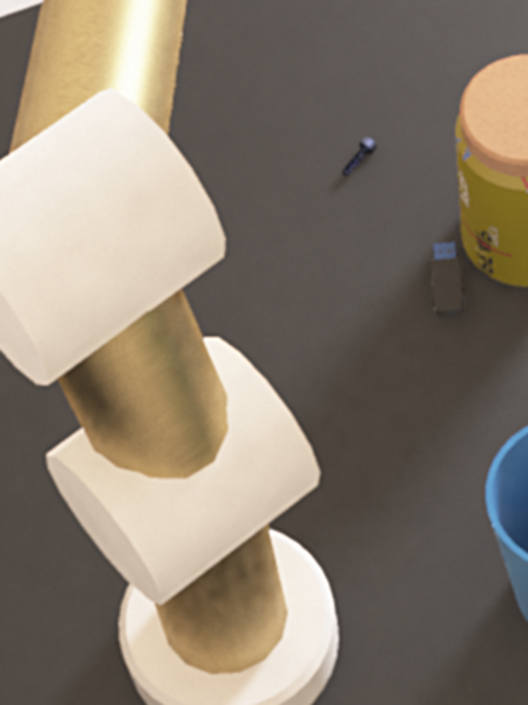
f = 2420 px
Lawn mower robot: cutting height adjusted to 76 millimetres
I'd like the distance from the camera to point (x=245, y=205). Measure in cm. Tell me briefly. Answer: Looks like 139.3 cm.
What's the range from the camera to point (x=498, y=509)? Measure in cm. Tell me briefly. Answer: The camera is 117.7 cm from point (x=498, y=509).
